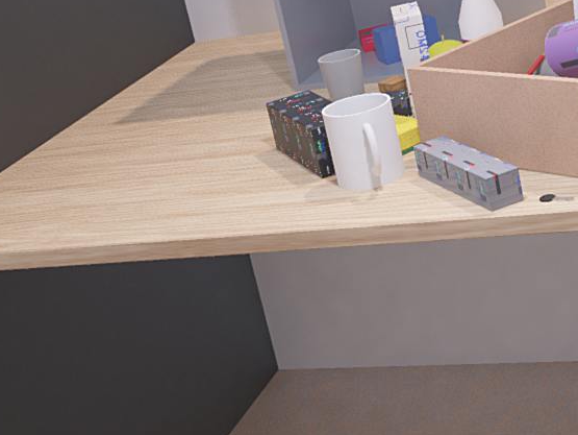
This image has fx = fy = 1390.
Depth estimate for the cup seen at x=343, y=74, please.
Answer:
The camera sees the cup seen at x=343, y=74 at a depth of 2.06 m.
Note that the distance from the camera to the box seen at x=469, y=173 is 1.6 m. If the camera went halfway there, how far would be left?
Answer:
That comes to 0.8 m.
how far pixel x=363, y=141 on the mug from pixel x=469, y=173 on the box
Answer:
Between pixel x=363, y=141 on the mug and pixel x=469, y=173 on the box, the distance is 0.18 m.
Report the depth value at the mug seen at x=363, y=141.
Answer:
Measured from the camera, the mug seen at x=363, y=141 is 1.73 m away.
